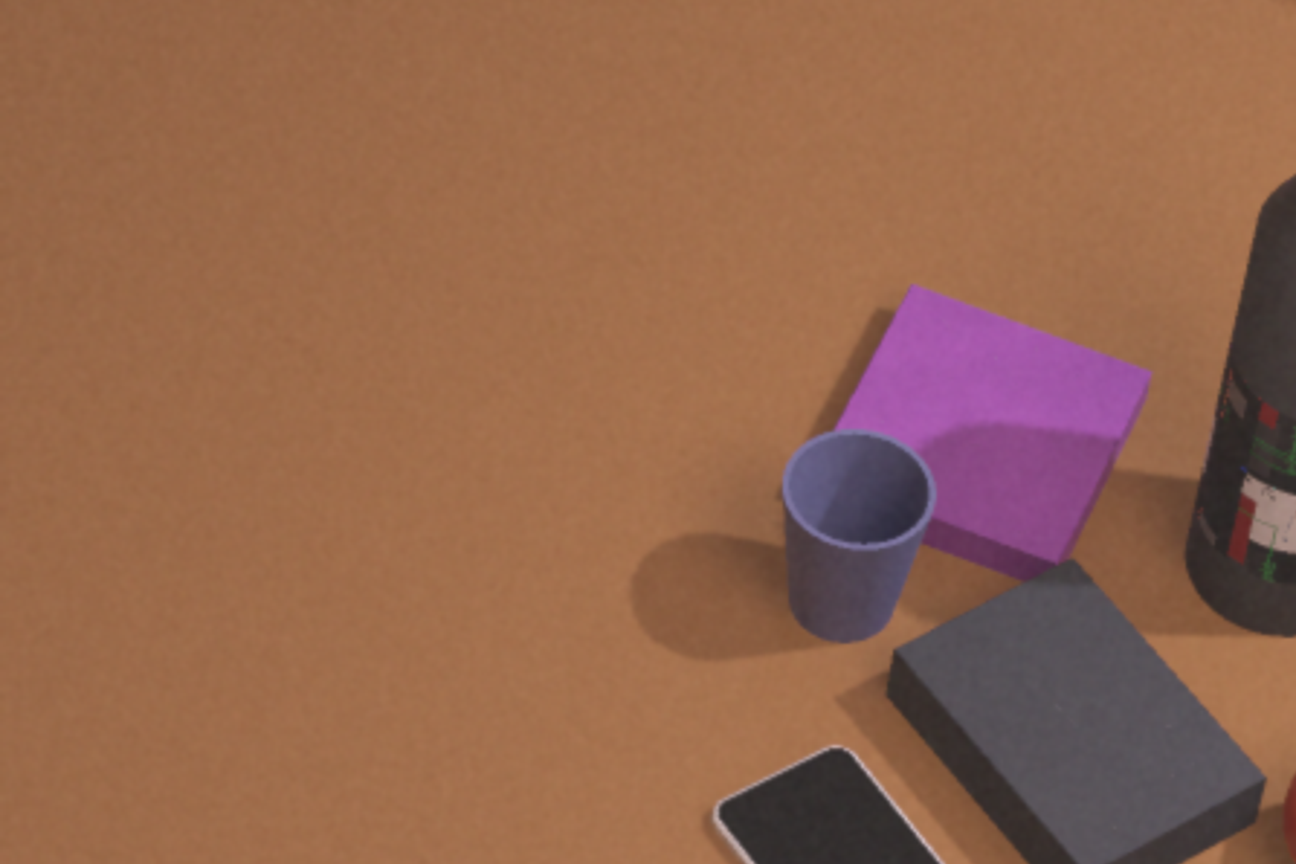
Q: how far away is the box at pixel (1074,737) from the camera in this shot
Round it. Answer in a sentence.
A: The camera is 2.9 m from the box at pixel (1074,737).
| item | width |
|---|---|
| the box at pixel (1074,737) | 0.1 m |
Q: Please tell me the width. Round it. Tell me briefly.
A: 0.1 m wide.
